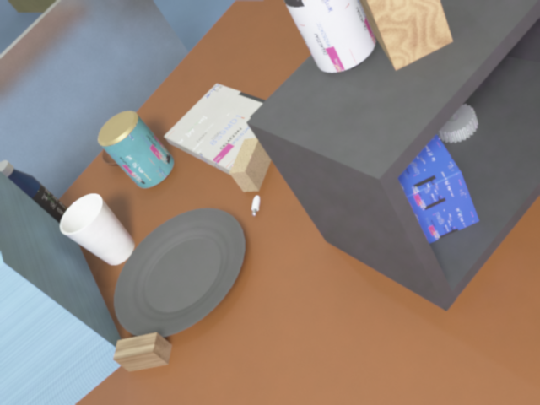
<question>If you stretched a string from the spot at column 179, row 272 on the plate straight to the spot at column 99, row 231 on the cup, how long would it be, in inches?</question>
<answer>It's about 5.1 inches.</answer>
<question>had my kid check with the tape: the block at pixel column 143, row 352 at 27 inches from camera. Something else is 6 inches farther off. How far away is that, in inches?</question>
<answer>That would be 33 inches.</answer>
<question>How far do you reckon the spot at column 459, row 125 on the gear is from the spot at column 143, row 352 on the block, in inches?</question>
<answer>Straight line: 17.1 inches.</answer>
